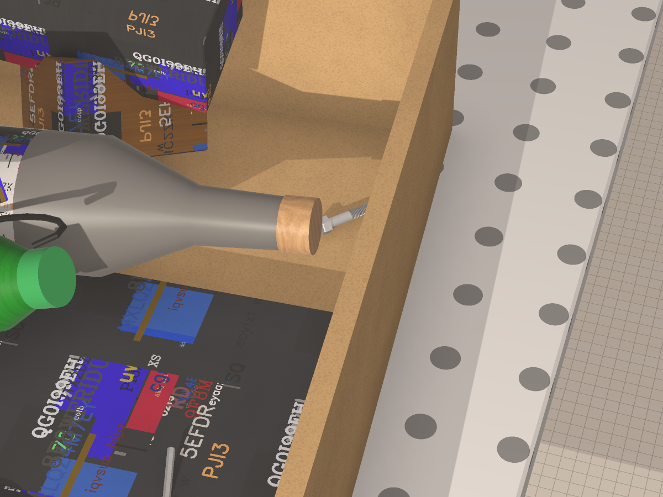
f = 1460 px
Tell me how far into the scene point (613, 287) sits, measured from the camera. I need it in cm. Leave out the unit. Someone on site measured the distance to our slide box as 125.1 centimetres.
175.6
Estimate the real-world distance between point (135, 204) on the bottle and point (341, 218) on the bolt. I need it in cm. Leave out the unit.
15.1
